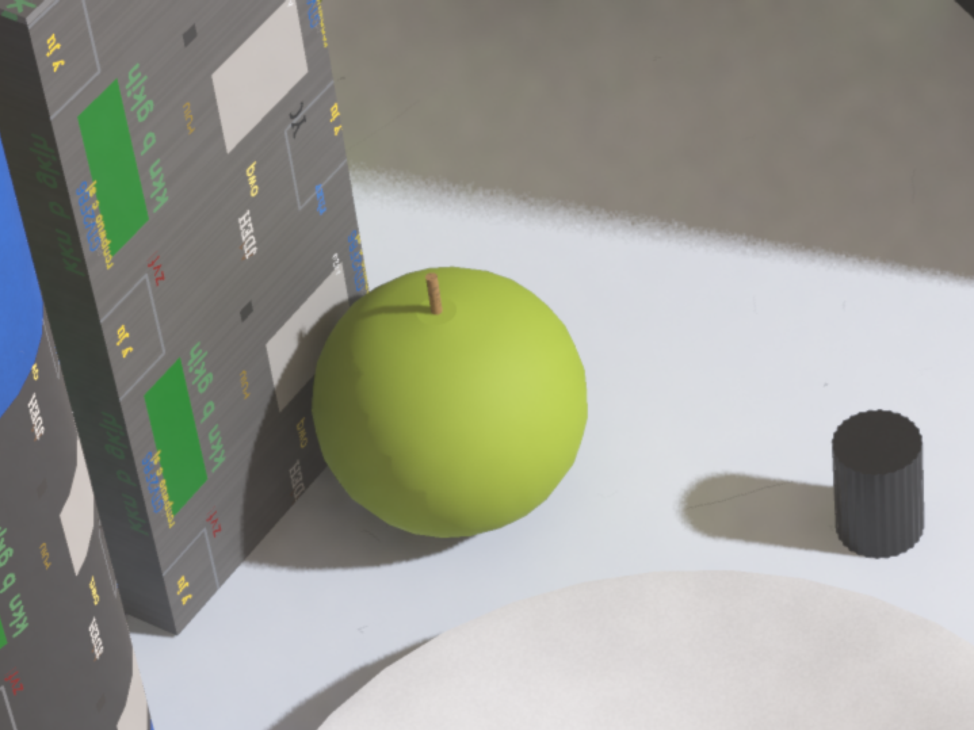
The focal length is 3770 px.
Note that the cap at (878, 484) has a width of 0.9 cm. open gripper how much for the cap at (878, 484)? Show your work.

Physical span ≈ 0.9 cm, as given
There's nothing to calculate: the width is 0.9 cm.
